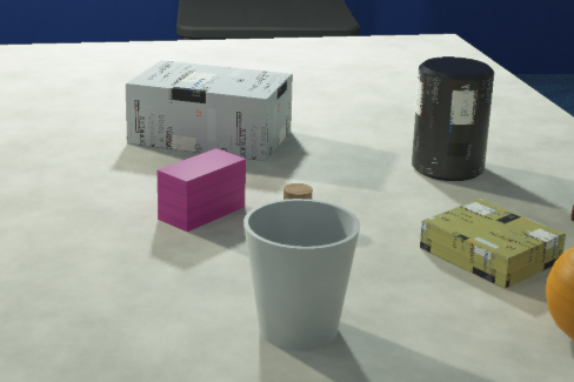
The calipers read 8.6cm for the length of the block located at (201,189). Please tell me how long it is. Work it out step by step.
Real size ≈ 8.6 cm (from the question)
There's nothing to calculate: the length is 8.6 cm.
